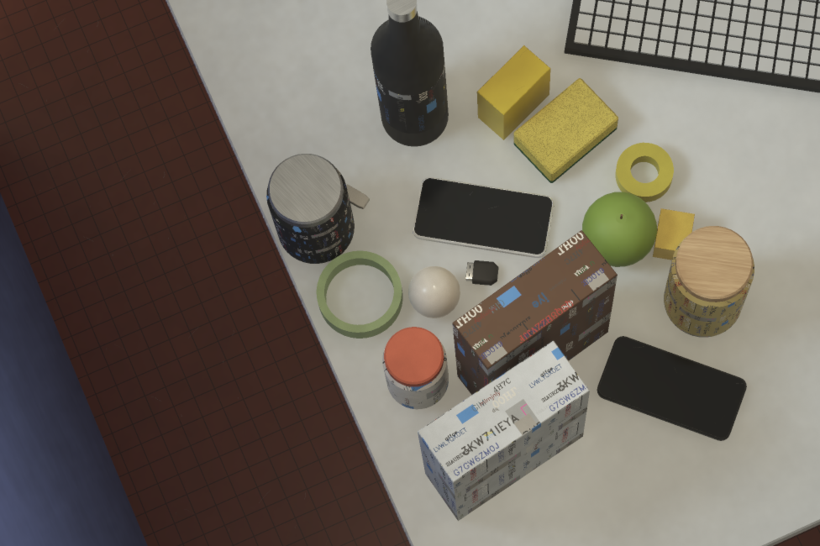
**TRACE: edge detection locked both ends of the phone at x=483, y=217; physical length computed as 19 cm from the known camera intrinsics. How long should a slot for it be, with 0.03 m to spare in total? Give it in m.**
0.22 m

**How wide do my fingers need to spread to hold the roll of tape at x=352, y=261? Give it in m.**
Roughly 0.12 m

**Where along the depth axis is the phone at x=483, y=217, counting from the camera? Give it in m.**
Roughly 2.97 m

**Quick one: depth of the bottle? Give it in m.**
Roughly 2.77 m

